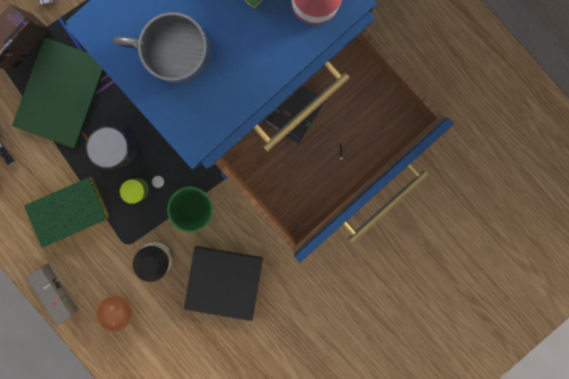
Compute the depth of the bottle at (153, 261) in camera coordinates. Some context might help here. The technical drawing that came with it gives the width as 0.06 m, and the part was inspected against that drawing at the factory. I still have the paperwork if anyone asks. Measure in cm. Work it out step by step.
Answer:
Physical size = 6.0 cm (as stated)
Edges: (141, 249), (165, 273)
Size in the image = √((165 - 141)² + (273 - 249)²) = 34 px
Focal length ≈ 1280 px
Distance from the camera = focal length · physical size / size in the image = 1280 · 6.0 / 34 = 225.9 cm
